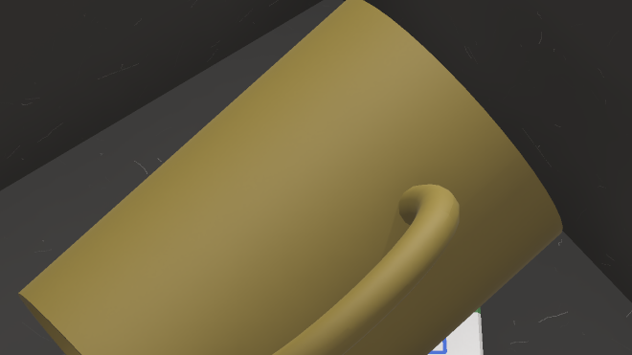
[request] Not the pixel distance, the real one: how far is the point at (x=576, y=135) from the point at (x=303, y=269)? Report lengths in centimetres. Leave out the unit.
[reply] 12.1
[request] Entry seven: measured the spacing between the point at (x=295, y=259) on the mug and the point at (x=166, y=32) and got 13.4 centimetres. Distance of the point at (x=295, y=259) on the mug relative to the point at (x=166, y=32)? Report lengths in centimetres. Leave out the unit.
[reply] 13.4
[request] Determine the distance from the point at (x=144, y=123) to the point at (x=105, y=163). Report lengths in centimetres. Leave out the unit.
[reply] 1.6
